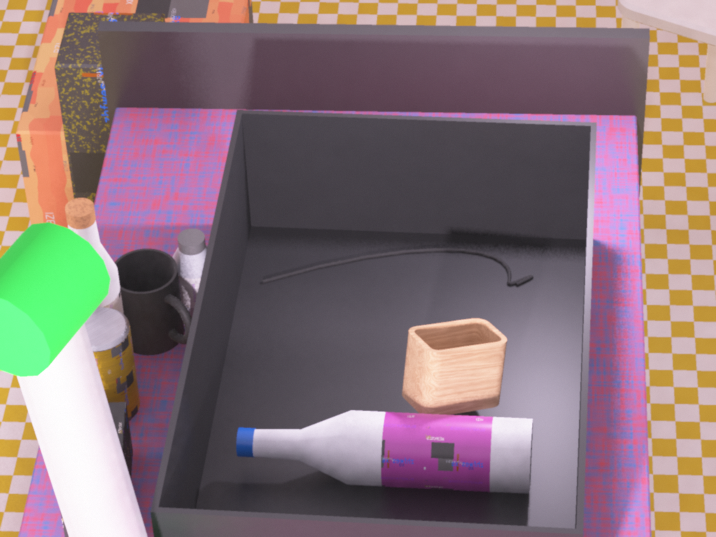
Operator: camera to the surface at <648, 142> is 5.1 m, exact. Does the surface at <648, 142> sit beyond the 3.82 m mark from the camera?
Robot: Yes
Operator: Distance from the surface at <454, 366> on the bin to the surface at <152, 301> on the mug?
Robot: 0.43 m
